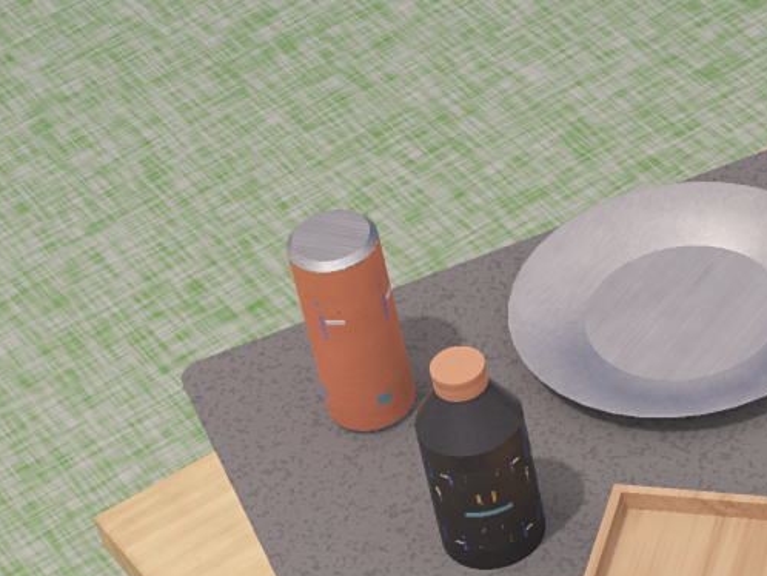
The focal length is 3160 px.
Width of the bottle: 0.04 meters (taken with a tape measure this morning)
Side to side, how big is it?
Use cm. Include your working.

True size ~ 4.0 cm (as stated)
So the width is 4.0 cm.
